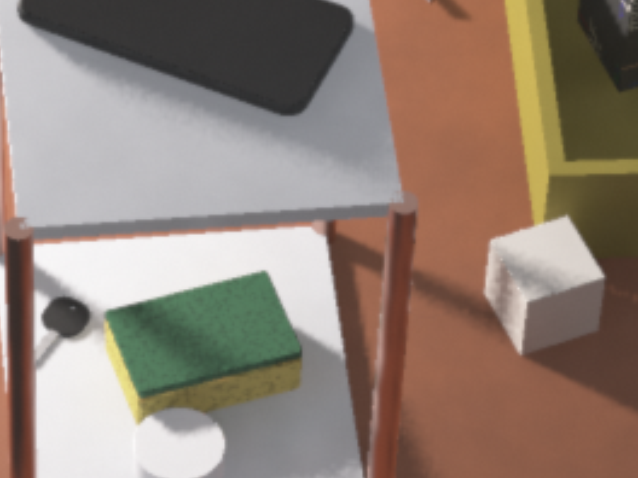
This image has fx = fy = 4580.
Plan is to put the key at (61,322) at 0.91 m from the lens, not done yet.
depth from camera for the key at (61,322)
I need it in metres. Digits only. 2.58
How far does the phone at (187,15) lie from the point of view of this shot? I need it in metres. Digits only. 2.32
